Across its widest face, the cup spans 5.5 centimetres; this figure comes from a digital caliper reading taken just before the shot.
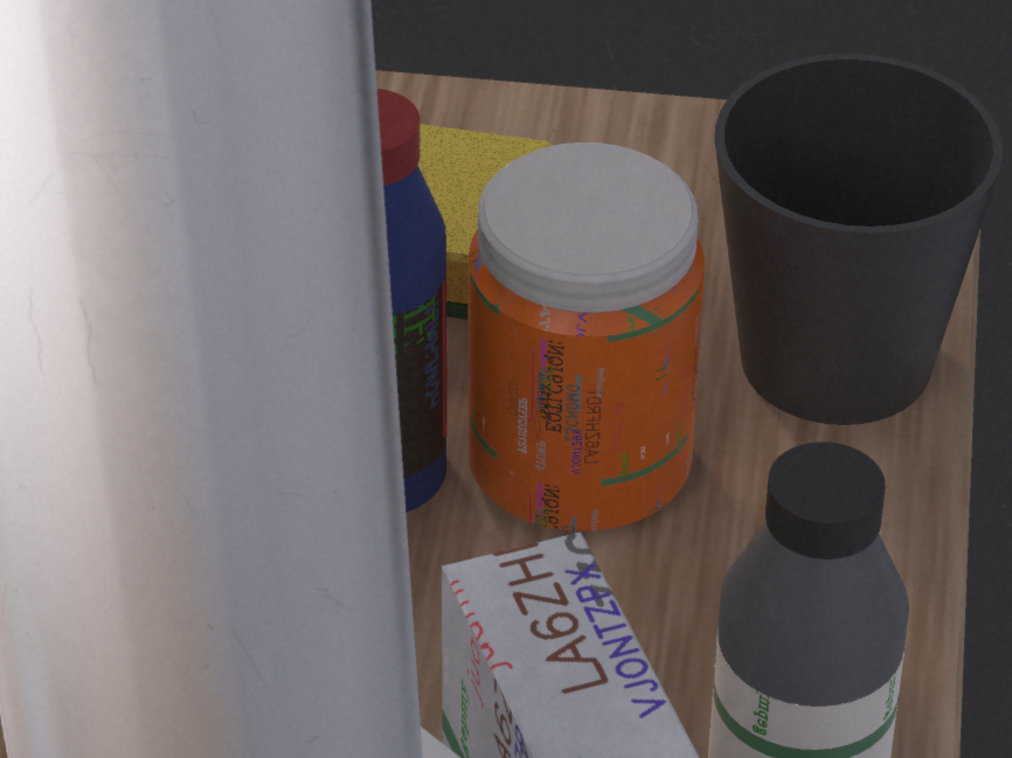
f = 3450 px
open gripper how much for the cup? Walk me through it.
Actual size ~ 5.5 cm (your figure)
So the width is 5.5 cm.
